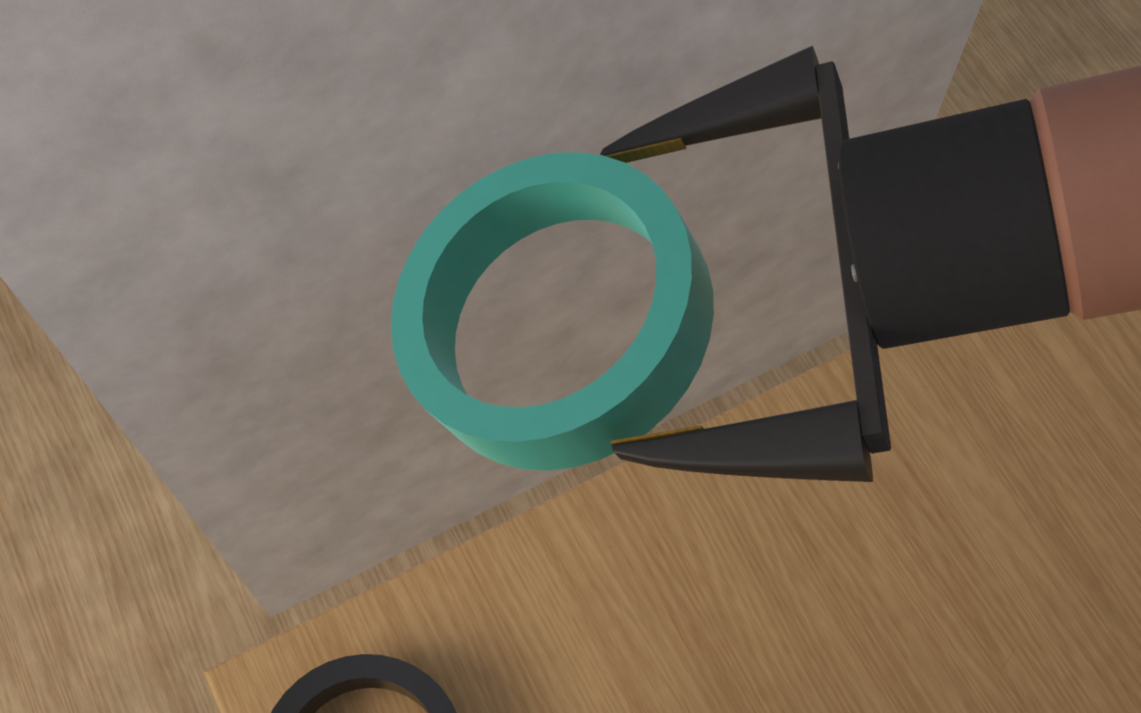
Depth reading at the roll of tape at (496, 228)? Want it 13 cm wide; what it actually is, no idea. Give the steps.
Actual size ≈ 9.6 cm
Endpoints: (414, 395), (688, 231)
Size in pixels = √((688 - 414)² + (395 - 231)²) = 319 px
Focal length ≈ 1430 px
Distance = focal length × actual size / size in pixels = 1430 × 9.6 / 319 = 43.0 cm
